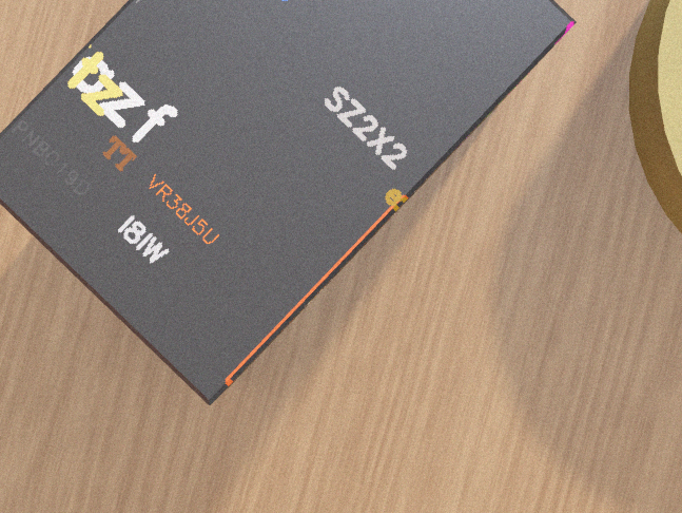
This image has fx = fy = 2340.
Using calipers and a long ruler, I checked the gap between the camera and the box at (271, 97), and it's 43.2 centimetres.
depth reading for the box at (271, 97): 43.2 centimetres
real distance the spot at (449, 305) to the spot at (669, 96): 8.3 centimetres
